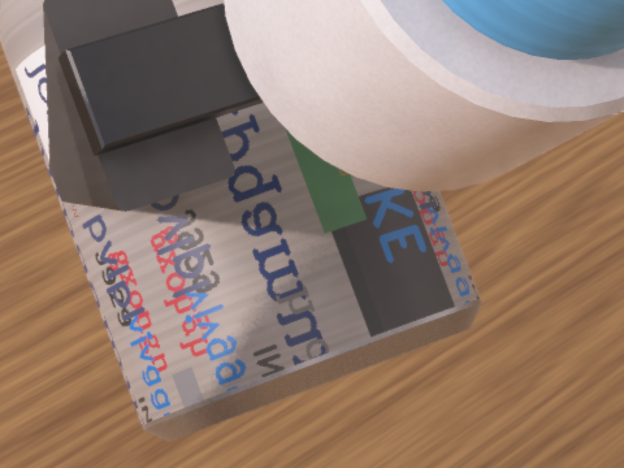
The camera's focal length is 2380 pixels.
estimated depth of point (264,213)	45.5 centimeters
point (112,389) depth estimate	65.3 centimeters
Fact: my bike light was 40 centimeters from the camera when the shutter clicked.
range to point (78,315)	68.4 centimeters
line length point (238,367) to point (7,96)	35.9 centimeters
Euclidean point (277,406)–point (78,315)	7.2 centimeters
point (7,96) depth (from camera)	79.6 centimeters
